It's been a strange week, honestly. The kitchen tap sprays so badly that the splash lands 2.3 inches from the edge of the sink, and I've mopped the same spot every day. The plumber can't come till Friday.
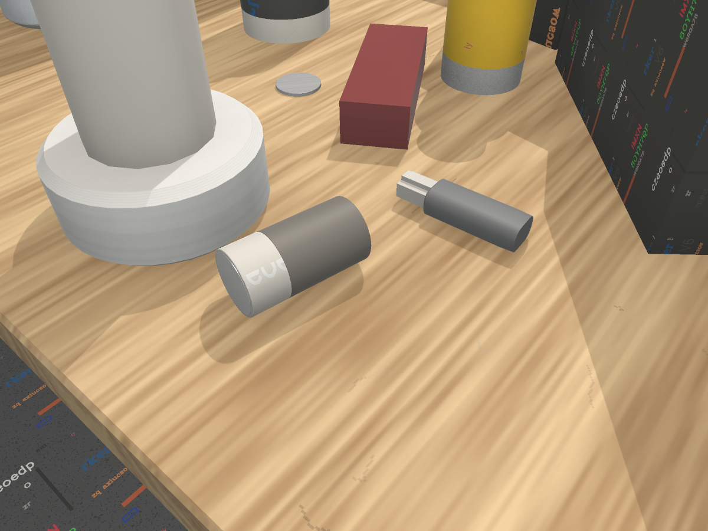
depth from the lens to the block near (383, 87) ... 11.2 inches
